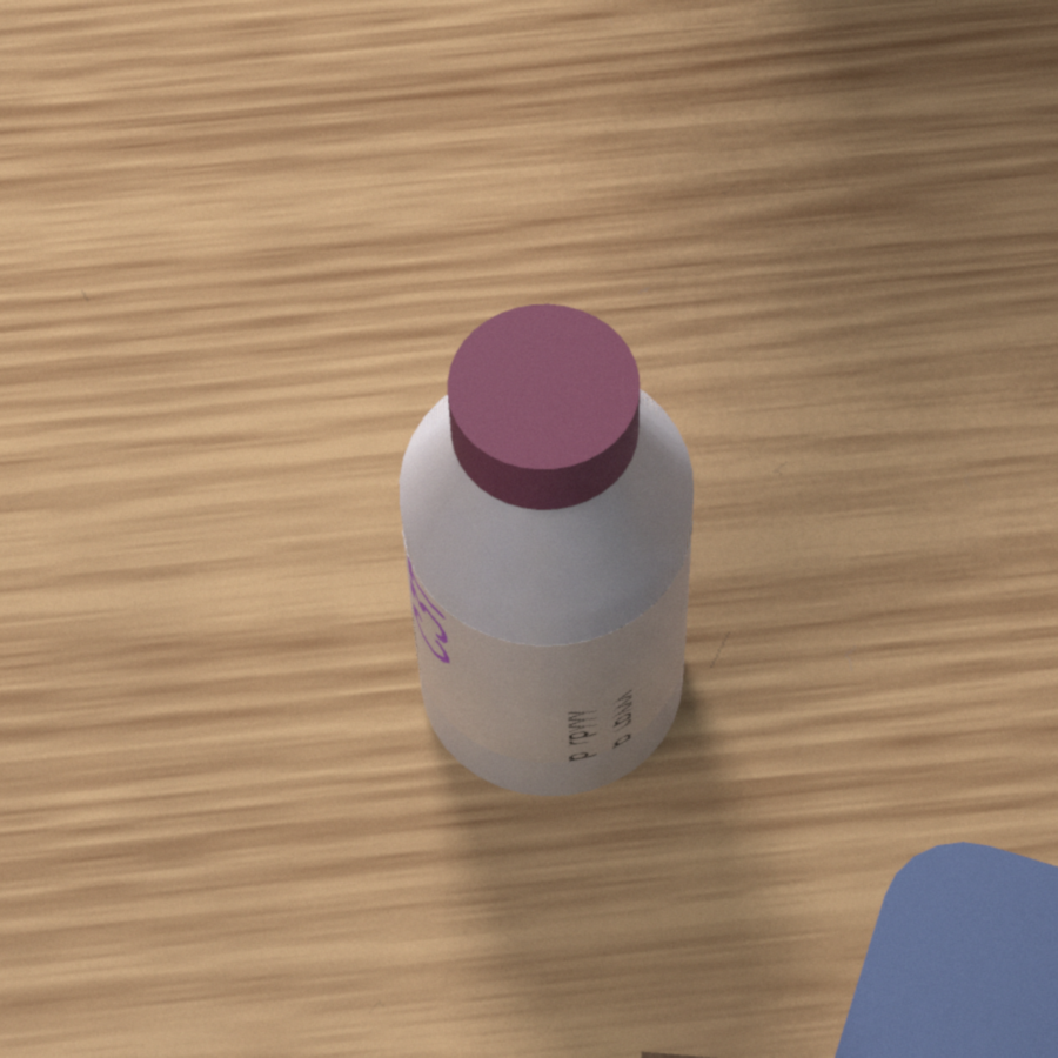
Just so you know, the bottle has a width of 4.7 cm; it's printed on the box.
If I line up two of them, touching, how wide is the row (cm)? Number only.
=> 9.4
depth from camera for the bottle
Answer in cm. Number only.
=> 48.5
